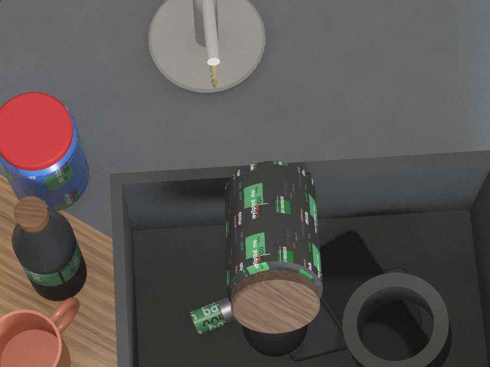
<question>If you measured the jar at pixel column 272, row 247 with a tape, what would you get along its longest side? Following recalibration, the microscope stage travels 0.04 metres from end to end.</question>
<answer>Approximately 0.16 metres.</answer>
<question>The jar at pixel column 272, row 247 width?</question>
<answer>Approximately 0.09 metres.</answer>
